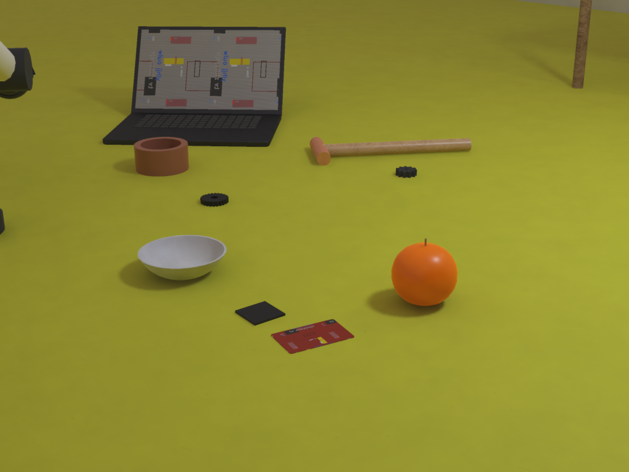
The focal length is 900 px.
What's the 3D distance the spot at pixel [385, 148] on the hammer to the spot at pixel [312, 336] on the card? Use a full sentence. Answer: The Euclidean distance from the spot at pixel [385, 148] on the hammer to the spot at pixel [312, 336] on the card measures 30.1 in.
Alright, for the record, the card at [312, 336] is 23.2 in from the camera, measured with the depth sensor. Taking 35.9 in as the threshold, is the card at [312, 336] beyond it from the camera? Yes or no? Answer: no
